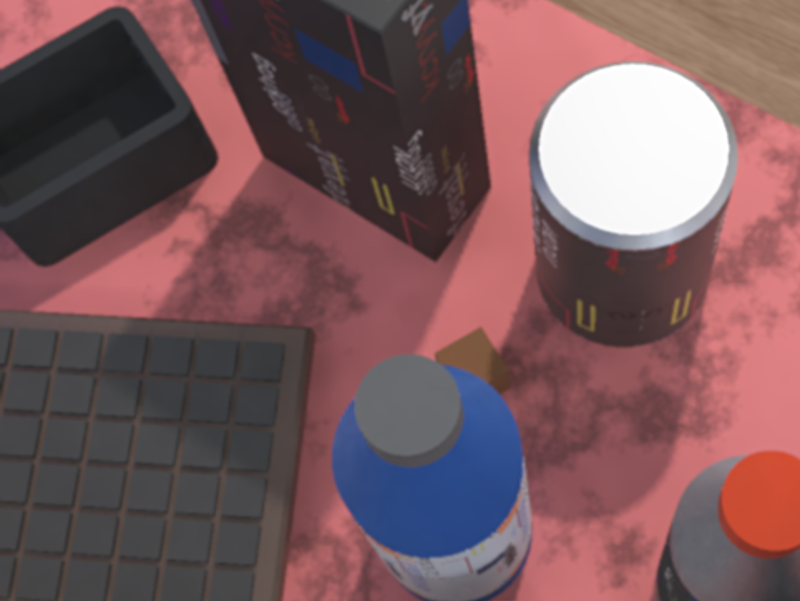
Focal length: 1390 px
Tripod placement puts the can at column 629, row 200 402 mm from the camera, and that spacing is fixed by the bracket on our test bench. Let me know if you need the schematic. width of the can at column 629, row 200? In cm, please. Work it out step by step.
Distance ≈ 40.2 cm (your figure)
Opposite edges: (530, 179), (721, 227)
Apparent size = √((721 − 530)² + (227 − 179)²) = 197 px
Physical size = distance × apparent size ÷ focal length = 40.2 × 197 ÷ 1390 = 5.7 cm
